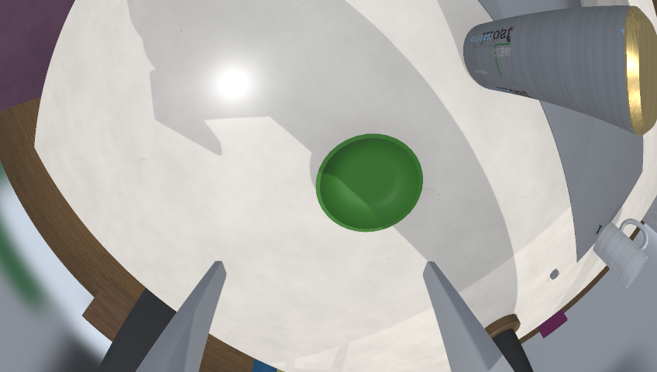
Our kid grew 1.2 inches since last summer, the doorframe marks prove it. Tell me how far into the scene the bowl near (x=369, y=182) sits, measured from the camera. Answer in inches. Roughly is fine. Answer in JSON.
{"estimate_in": 7}
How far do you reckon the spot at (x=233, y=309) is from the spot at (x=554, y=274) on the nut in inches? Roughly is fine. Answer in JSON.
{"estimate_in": 20}
